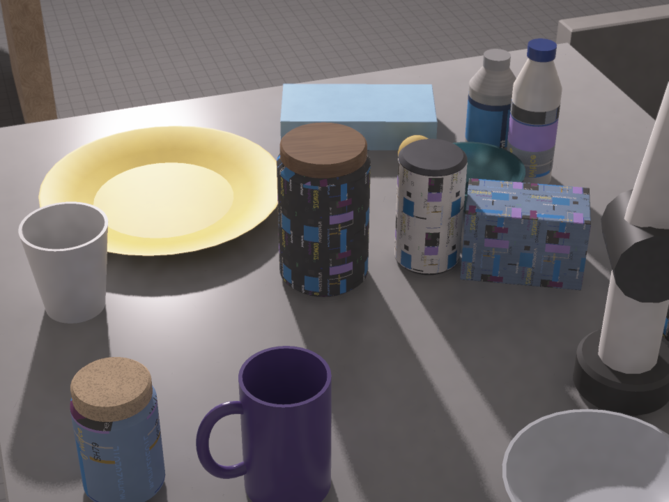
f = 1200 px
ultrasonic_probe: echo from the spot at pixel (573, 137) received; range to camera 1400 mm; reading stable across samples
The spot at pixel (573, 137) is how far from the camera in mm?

1400 millimeters

